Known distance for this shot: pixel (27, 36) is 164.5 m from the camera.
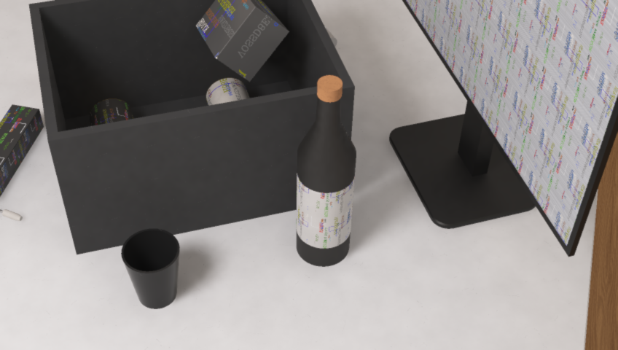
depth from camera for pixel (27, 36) It looks closer to 164.5 centimetres, so I'd double-check that 164.5 m.
